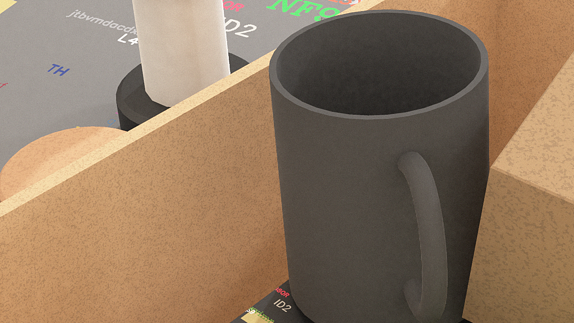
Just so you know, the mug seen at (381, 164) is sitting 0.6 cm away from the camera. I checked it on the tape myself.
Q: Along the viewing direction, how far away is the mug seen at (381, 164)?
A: I think there's been a mix-up: it looks like 0.599 meters, not 0.6 cm.
